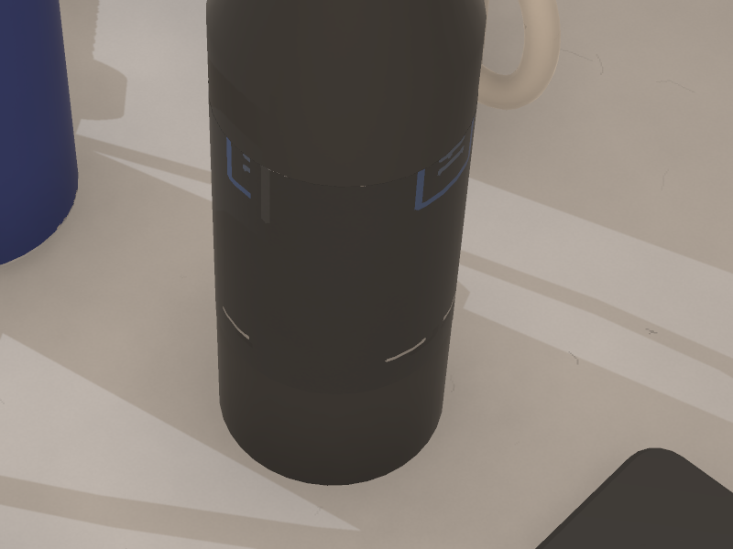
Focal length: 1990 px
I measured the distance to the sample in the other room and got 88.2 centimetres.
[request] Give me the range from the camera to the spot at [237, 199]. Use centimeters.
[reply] About 44.3 centimetres
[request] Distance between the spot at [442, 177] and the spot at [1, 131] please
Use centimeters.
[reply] About 13.5 centimetres
